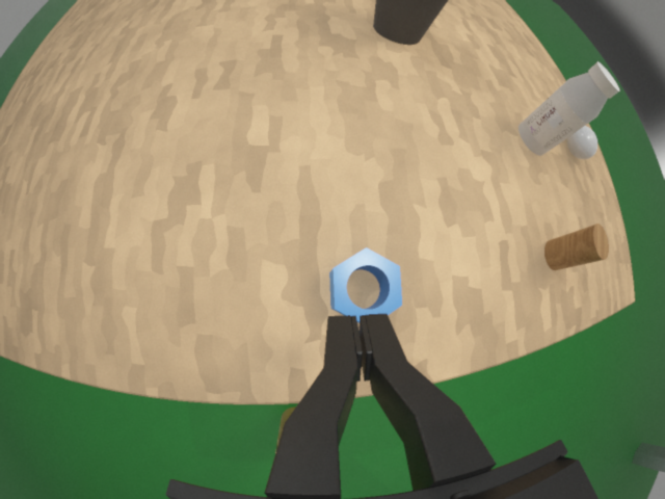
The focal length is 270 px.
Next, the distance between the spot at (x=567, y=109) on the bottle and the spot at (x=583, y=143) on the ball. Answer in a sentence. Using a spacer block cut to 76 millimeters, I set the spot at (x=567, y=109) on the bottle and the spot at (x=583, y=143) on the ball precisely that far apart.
Measured in 3D, the distance from the spot at (x=567, y=109) on the bottle to the spot at (x=583, y=143) on the ball is 76 millimeters.
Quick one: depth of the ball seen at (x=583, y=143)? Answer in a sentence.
Relative to the camera, the ball seen at (x=583, y=143) sits at a depth of 163 millimeters.
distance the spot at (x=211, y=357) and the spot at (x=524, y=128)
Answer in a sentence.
The Euclidean distance from the spot at (x=211, y=357) to the spot at (x=524, y=128) measures 277 millimeters.
